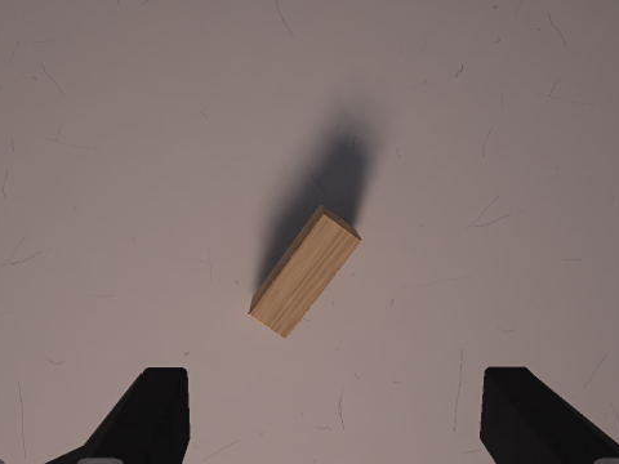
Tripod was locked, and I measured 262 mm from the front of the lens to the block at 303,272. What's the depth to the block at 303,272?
262 mm
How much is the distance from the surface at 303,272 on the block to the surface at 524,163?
Approx. 138 mm
